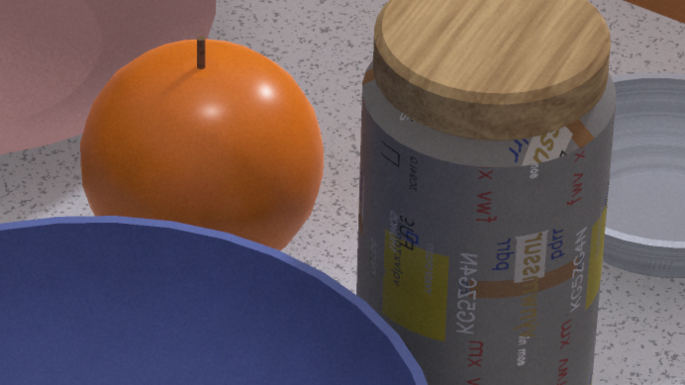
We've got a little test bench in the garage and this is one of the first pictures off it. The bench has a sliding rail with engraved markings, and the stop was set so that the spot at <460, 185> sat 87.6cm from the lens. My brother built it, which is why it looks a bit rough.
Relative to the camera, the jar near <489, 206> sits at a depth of 87.9cm.
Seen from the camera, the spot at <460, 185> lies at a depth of 87.6cm.
